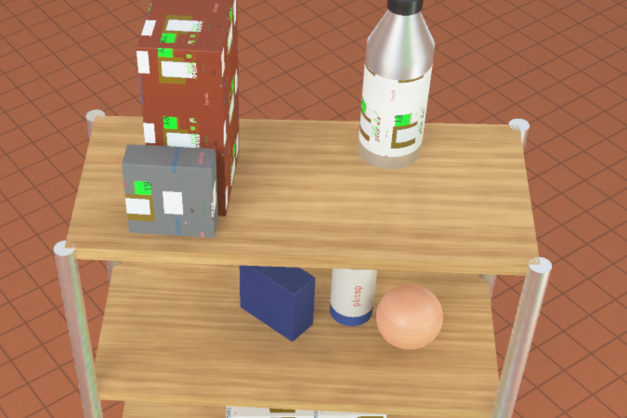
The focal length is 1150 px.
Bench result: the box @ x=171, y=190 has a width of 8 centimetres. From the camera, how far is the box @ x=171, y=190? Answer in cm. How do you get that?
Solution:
Actual size = 8.0 cm (from the question)
Edge pixels: (124, 188), (217, 193)
Size in pixels = sqrt((217 - 124)**2 + (193 - 188)**2) = 93 px
Distance = focal length * actual size / size in pixels = 1150 * 8.0 / 93 = 98.9 cm
